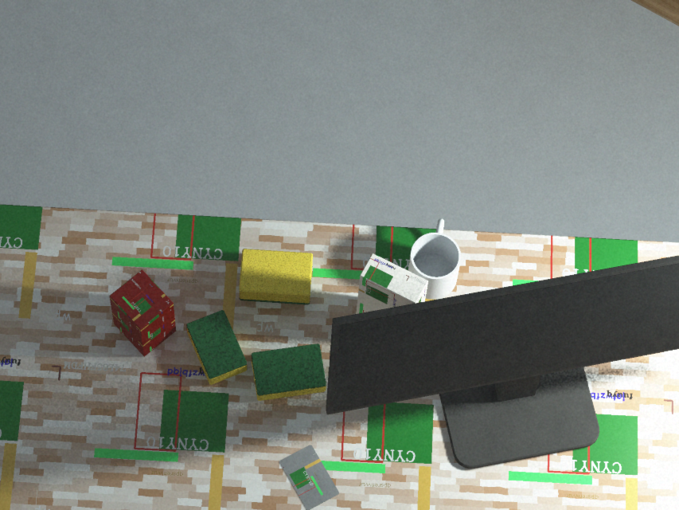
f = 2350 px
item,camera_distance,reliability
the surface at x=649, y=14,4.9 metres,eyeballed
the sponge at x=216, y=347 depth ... 3.47 metres
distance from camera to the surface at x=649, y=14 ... 4.66 metres
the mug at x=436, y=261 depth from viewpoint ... 3.56 metres
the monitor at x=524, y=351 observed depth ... 3.25 metres
